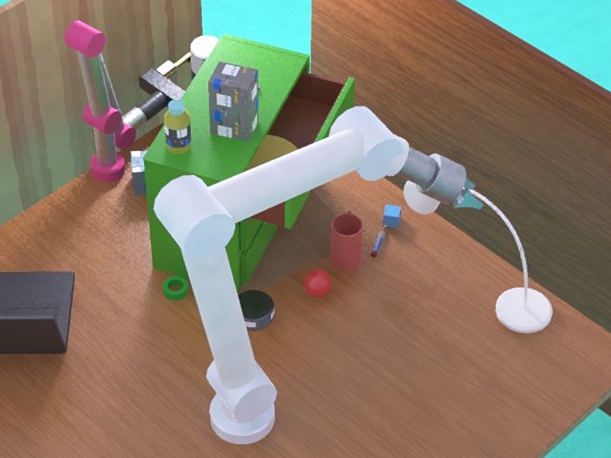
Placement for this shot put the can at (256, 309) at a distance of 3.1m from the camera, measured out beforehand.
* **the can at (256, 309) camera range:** 3.1m
